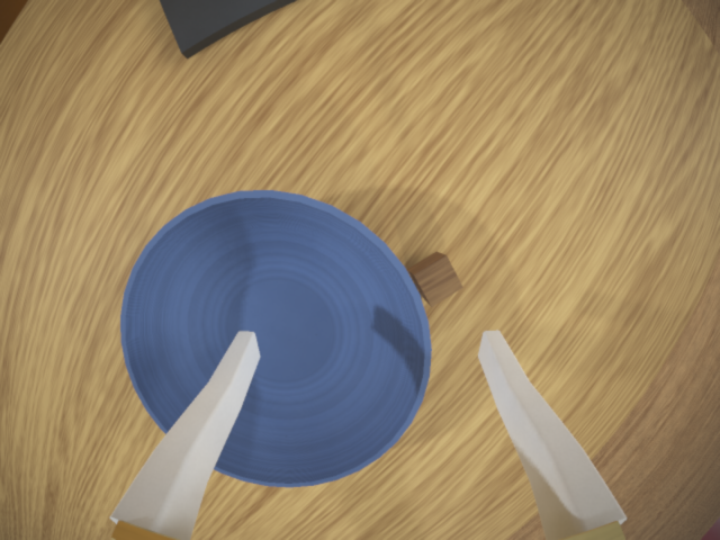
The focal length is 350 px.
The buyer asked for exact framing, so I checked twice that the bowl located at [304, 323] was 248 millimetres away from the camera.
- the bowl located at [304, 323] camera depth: 248 millimetres
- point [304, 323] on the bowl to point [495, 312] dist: 148 millimetres
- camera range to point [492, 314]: 260 millimetres
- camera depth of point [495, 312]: 260 millimetres
